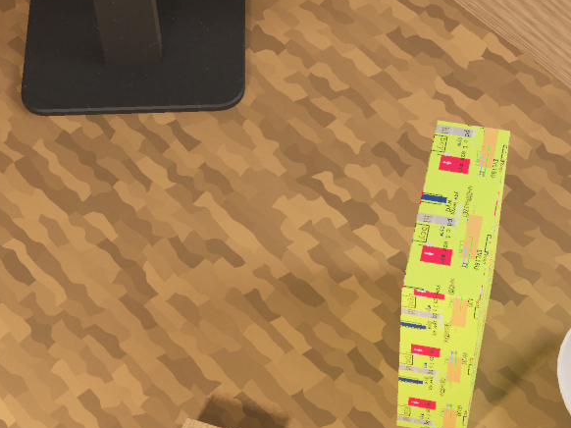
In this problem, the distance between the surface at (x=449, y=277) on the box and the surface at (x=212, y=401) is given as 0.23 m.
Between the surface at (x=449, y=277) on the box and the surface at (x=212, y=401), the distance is 0.23 m.
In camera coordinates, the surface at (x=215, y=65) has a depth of 1.31 m.
